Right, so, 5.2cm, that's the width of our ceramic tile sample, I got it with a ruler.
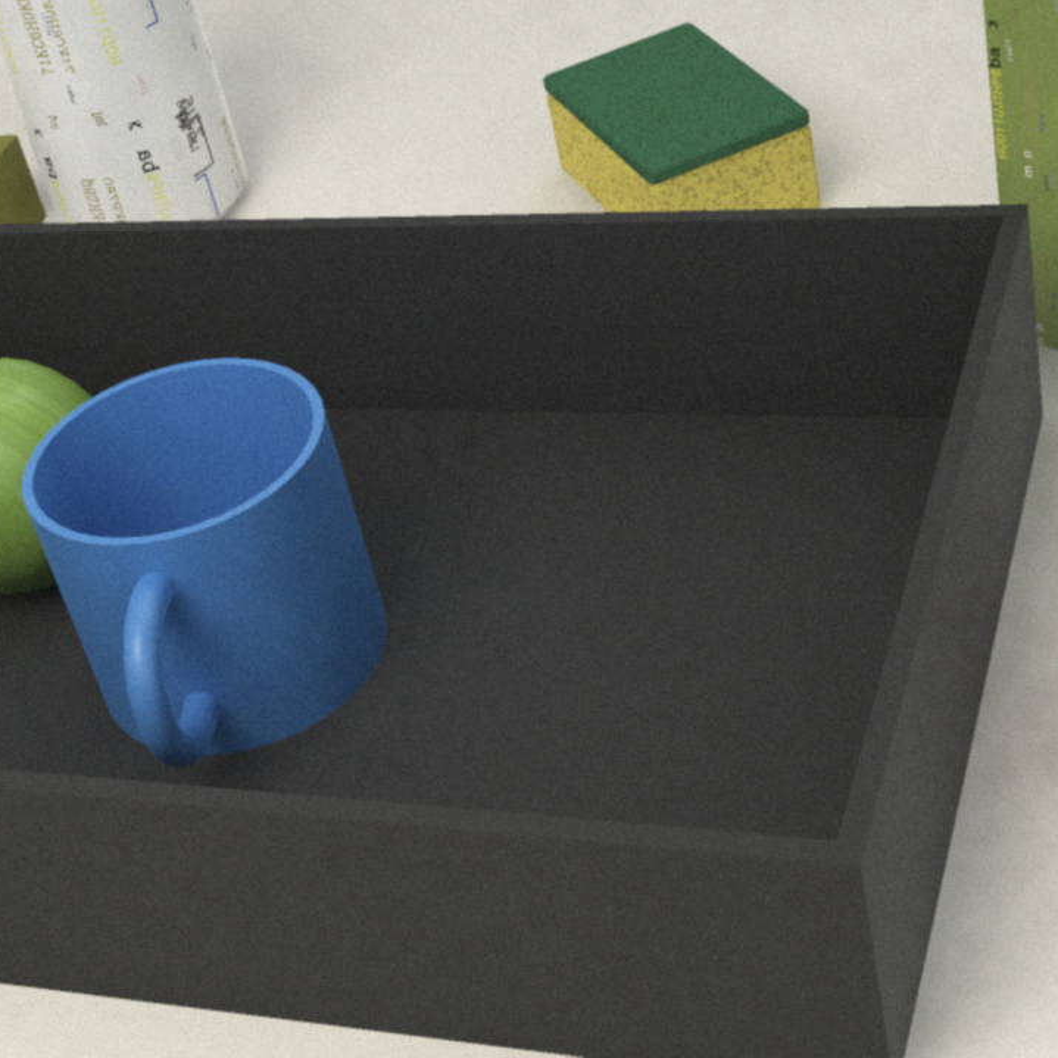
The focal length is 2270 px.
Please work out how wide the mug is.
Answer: roughly 8.5cm
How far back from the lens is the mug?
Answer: roughly 61.2cm
